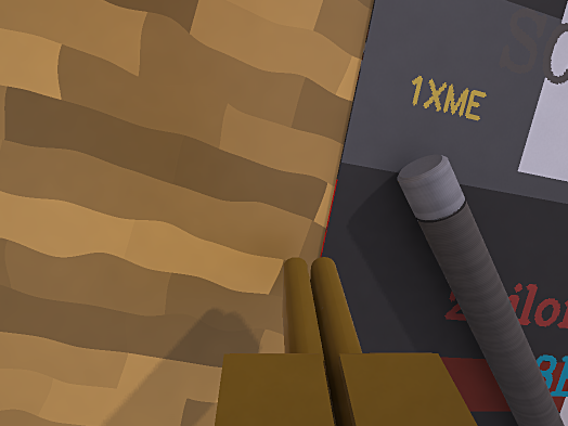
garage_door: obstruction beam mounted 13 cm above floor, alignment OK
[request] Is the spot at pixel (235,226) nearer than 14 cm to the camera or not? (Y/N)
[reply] Y.
